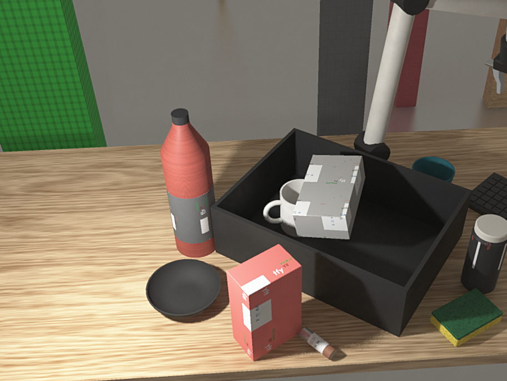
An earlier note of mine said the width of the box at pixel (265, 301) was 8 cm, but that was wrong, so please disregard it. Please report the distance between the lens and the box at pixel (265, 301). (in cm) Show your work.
True size ≈ 11.8 cm
Edges: (230, 306), (301, 299)
Size in the image = √((301 − 230)² + (306 − 299)²) = 71 px
Focal length ≈ 660 px
Distance = focal length × true size / size in the image = 660 × 11.8 / 71 = 109.7 cm
